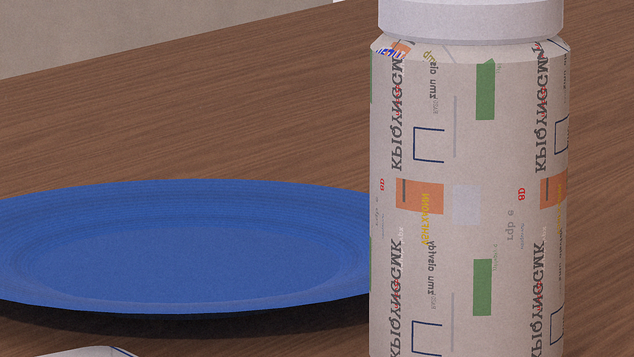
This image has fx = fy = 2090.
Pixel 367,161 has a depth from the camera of 1031 mm.
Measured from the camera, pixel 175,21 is 1611 mm away.
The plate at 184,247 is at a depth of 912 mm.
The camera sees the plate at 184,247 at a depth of 912 mm.
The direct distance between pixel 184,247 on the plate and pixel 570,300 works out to 172 mm.
